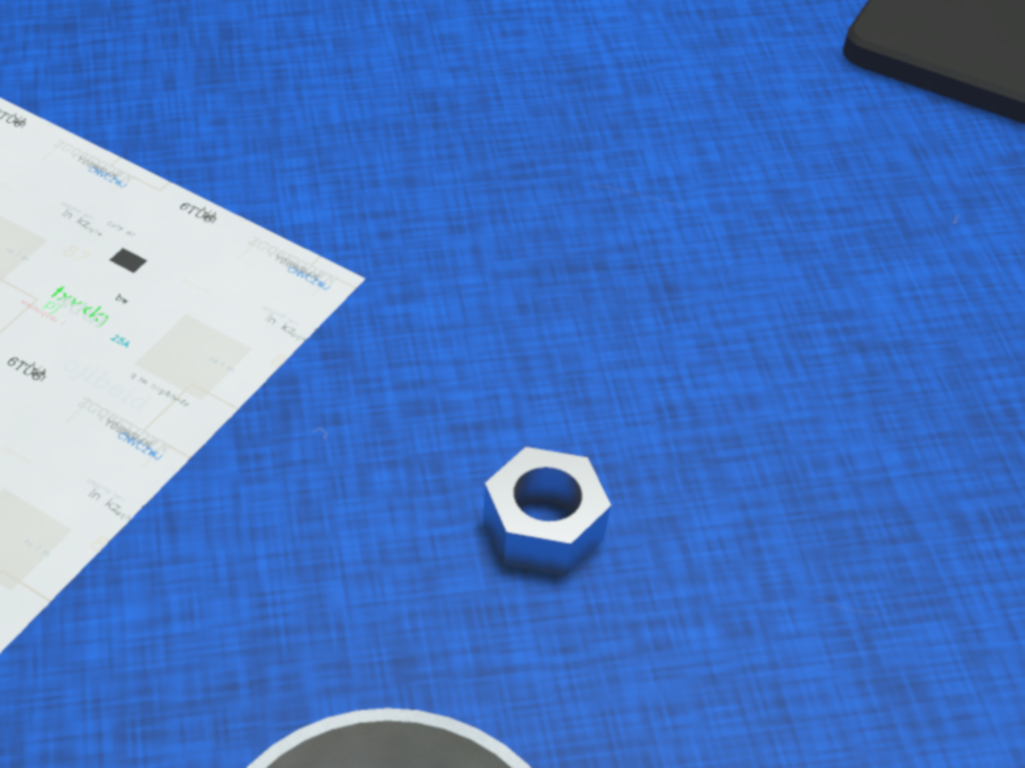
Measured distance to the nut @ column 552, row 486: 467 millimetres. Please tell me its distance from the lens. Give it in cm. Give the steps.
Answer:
Depth ≈ 46.7 cm (given)
No estimate is needed, so the answer is 46.7 cm.
